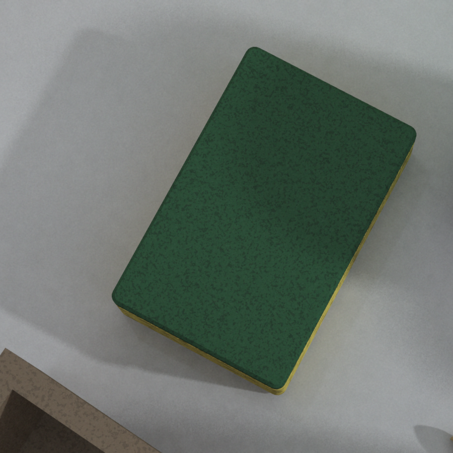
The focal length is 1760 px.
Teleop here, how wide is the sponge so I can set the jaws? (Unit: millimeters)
I'd say 61 millimetres.
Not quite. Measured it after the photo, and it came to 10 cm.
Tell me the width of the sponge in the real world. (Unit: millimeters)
100 millimetres
